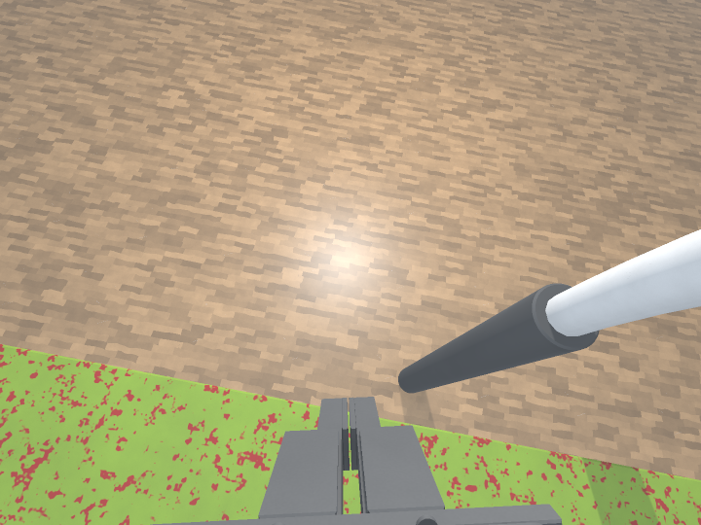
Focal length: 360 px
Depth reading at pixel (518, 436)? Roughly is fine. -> 123 cm
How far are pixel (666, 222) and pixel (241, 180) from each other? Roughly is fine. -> 195 cm
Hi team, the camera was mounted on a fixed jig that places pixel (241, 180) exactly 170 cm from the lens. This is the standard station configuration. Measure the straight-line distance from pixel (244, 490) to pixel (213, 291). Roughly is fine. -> 116 cm
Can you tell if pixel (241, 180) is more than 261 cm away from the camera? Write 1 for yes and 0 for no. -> 0
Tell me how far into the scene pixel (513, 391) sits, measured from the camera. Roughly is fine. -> 140 cm
